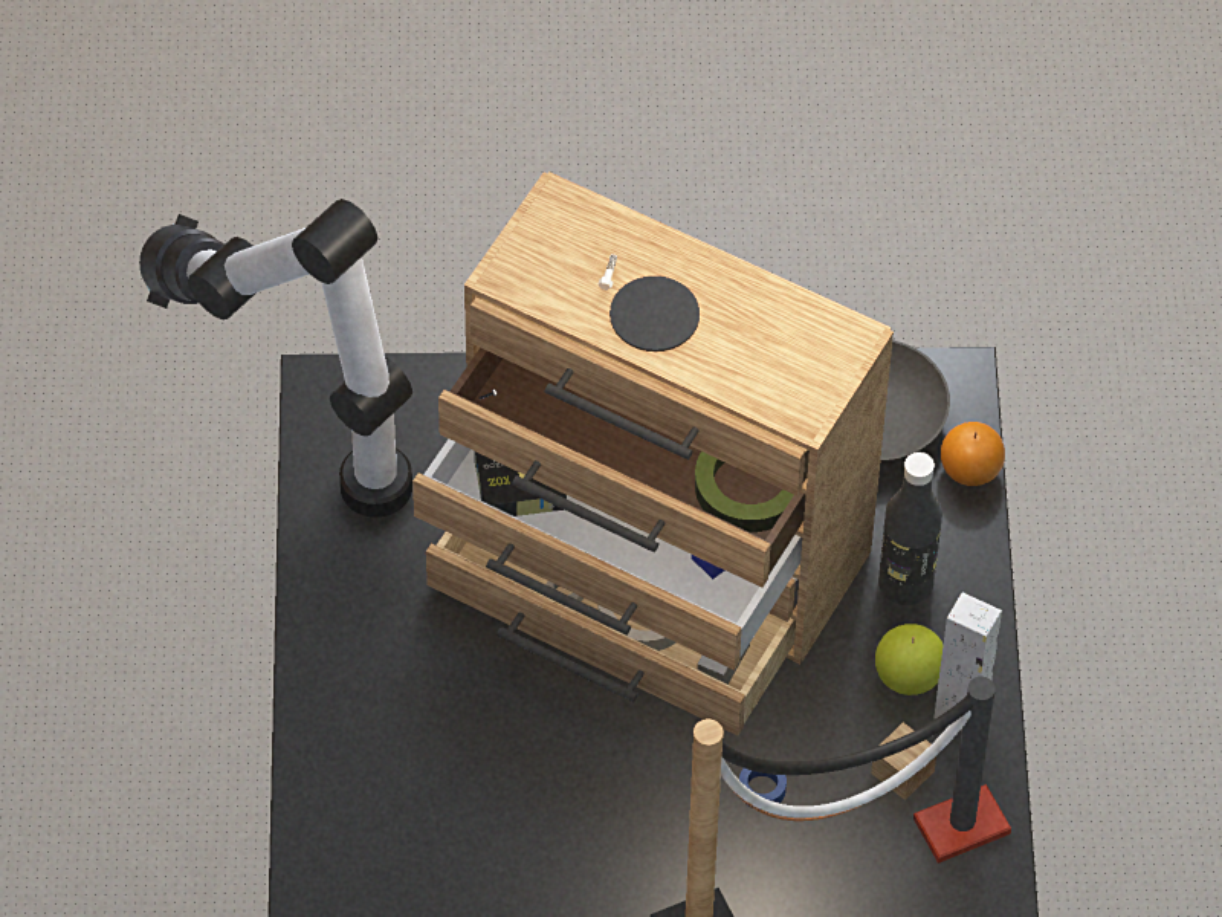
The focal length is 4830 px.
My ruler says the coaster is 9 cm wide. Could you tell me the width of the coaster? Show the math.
Physical span = 9.0 cm, as given
So the width is 9.0 cm.
